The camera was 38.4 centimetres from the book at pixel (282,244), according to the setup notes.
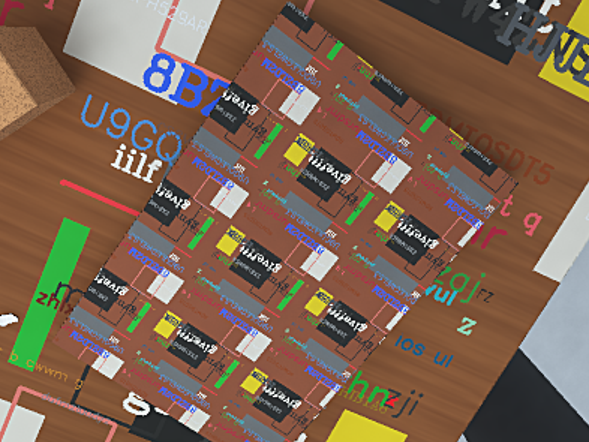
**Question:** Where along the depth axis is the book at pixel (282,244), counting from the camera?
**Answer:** 38.4 centimetres.

